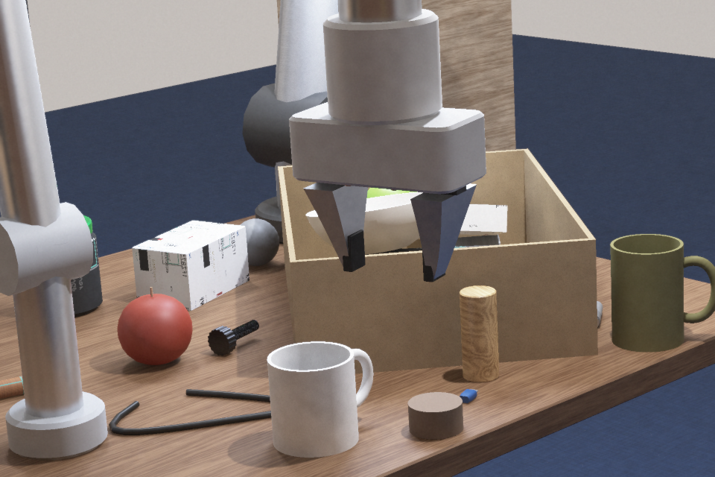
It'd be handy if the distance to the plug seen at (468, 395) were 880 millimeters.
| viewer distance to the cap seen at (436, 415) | 1559 millimeters |
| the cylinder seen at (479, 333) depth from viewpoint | 1681 millimeters |
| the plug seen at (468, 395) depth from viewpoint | 1645 millimeters |
